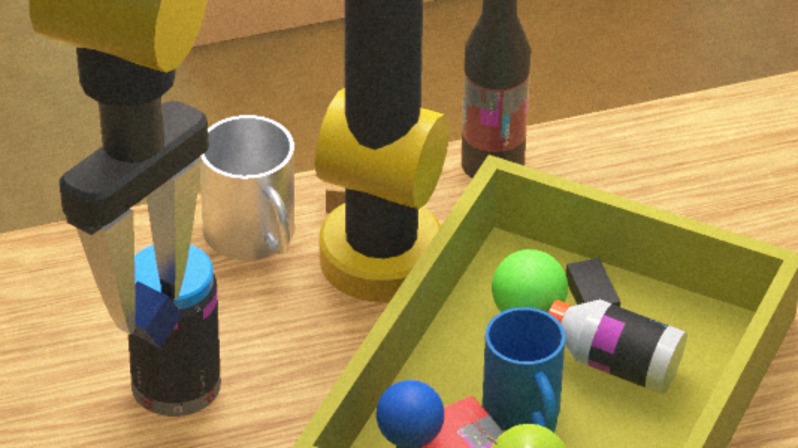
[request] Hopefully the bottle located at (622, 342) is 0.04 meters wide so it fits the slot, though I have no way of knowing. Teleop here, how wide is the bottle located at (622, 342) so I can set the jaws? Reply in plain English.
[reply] Probably around 0.05 meters.
